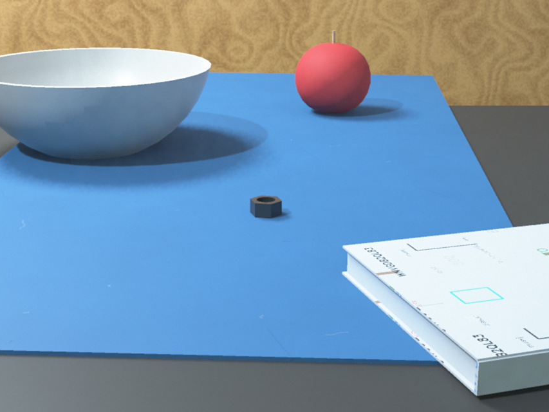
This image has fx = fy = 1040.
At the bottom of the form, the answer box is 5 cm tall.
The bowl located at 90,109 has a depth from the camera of 65.8 cm.
